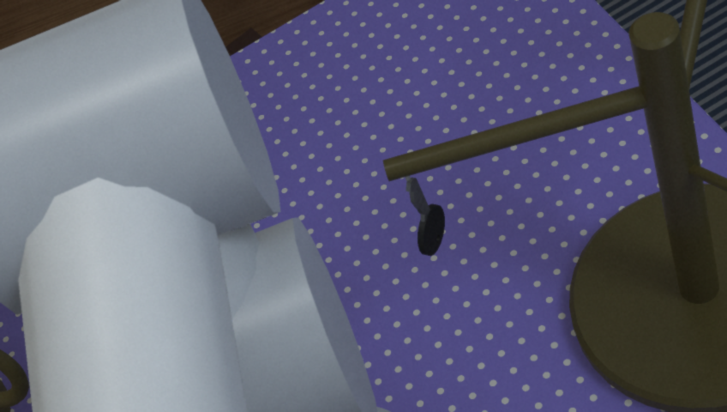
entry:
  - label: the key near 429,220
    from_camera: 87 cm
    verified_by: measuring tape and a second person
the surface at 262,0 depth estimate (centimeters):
281
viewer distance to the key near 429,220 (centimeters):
87
